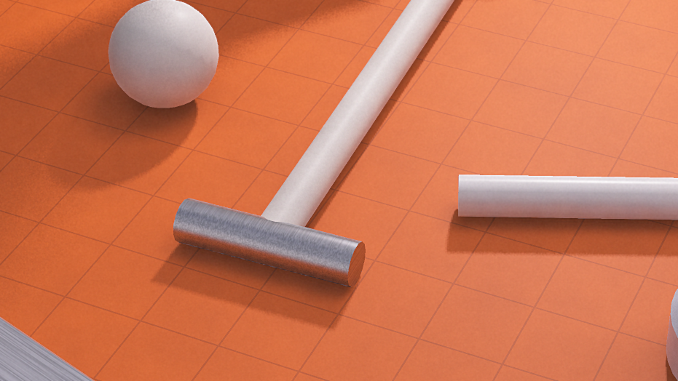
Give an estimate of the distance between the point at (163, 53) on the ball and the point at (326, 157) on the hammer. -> 126 millimeters
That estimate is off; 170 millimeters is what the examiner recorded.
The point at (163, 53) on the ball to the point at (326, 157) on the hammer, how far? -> 170 millimeters
